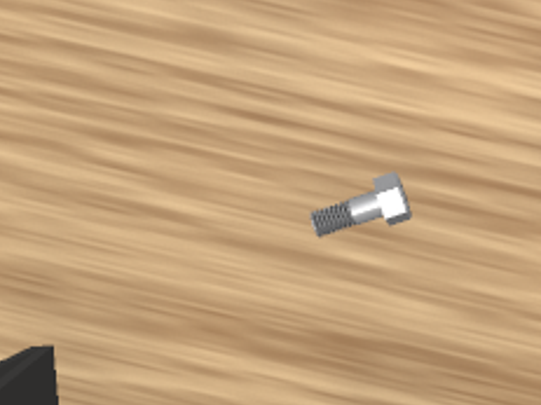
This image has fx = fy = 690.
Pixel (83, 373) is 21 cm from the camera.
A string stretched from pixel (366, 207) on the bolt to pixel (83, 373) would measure 9.7 cm.
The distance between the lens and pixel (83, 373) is 21 cm.
